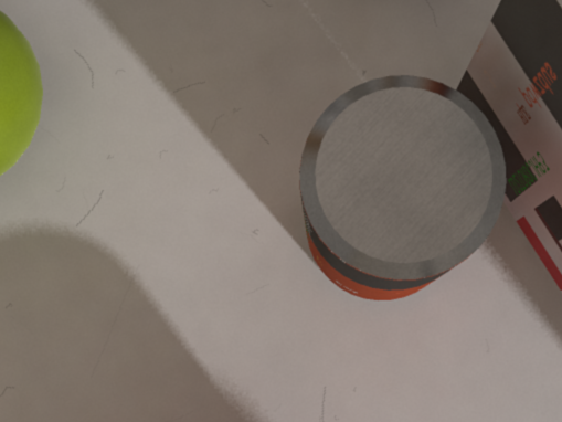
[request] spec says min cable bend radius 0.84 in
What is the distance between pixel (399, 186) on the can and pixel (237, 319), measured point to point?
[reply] 6 in
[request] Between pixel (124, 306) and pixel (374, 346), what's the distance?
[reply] 4 in
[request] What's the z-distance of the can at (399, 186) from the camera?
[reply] 13 in
